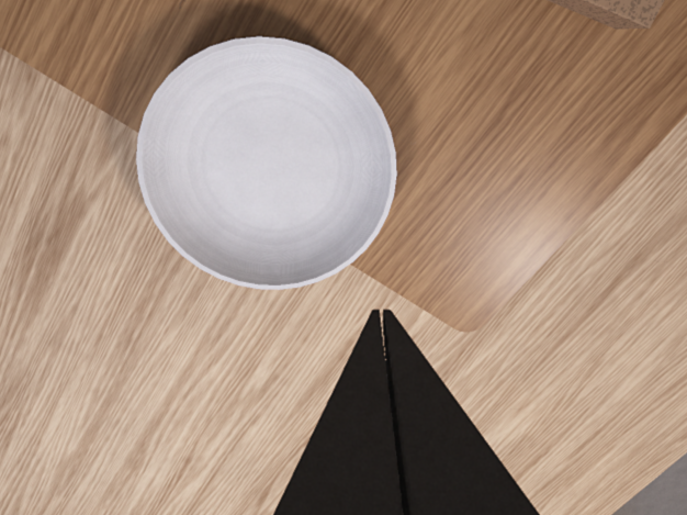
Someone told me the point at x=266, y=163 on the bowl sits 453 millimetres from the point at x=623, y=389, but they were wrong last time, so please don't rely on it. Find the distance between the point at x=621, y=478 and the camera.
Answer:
Around 449 millimetres
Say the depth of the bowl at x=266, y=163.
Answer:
Around 286 millimetres
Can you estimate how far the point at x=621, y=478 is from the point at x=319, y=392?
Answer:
Around 315 millimetres
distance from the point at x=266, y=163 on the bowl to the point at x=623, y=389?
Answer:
Around 353 millimetres
